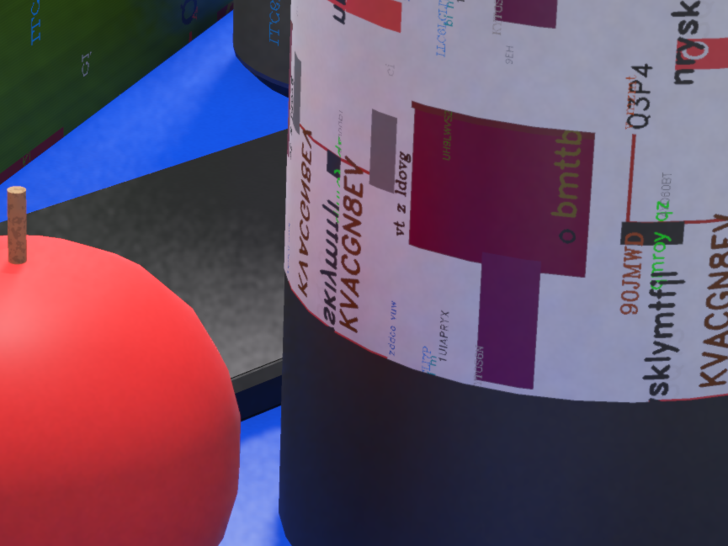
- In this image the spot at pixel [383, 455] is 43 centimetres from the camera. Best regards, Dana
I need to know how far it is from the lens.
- 43 centimetres
